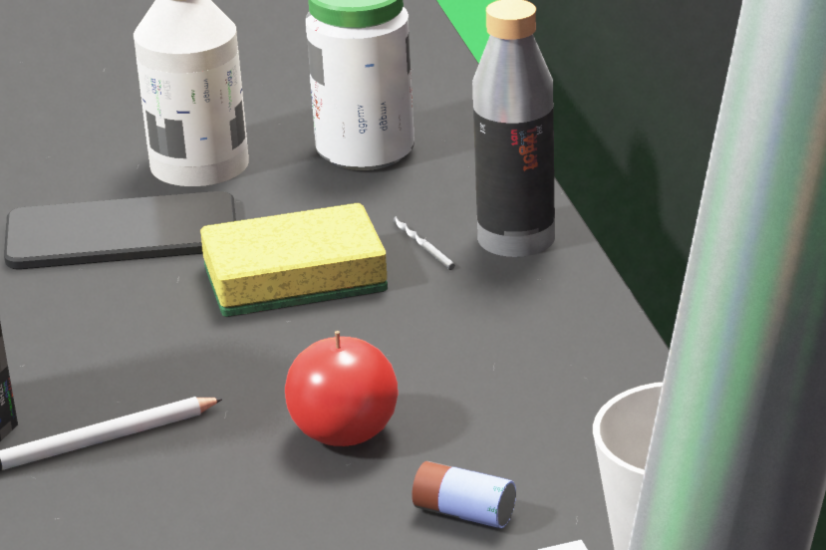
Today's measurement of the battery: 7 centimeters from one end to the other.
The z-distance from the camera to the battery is 155 centimeters.
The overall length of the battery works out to 7 centimeters.
